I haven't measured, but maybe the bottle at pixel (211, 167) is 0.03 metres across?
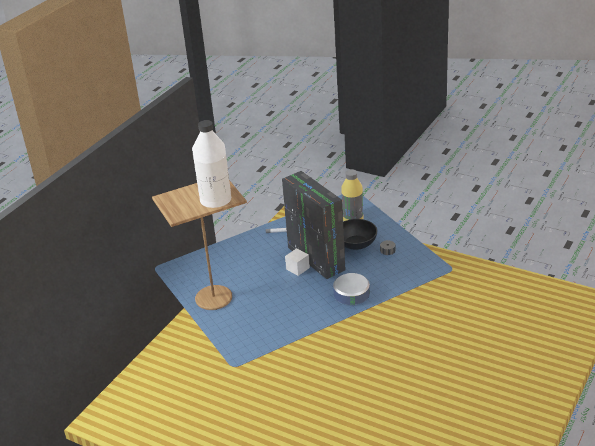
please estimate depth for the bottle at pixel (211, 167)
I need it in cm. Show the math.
Physical size ≈ 6.8 cm
Edge pixels: (194, 166), (226, 161)
Size in pixels = √((226 − 194)² + (166 − 161)²) = 32 px
Focal length ≈ 960 px
Distance from the camera = focal length × physical size / size in pixels = 960 × 6.8 / 32 = 204.0 cm
